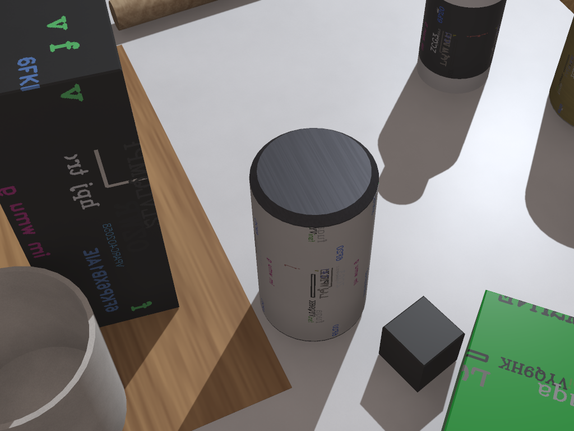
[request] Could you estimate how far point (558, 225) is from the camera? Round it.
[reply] 53 centimetres
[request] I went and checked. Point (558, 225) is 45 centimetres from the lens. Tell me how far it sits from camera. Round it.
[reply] 45 centimetres
